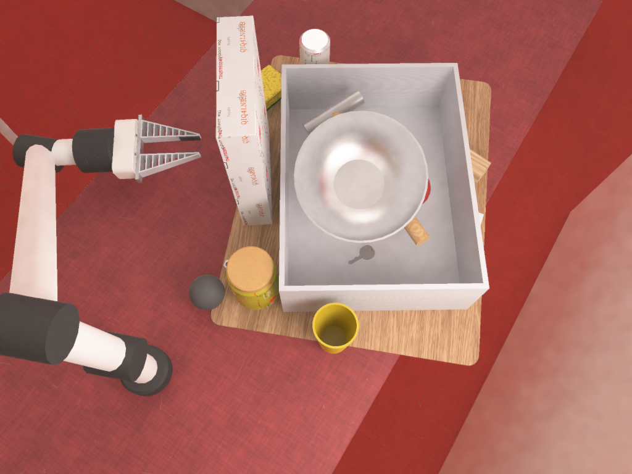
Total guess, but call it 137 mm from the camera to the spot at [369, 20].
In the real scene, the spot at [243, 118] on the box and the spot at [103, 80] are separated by 1525 mm, point to point.
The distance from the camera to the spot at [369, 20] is 1105 mm.
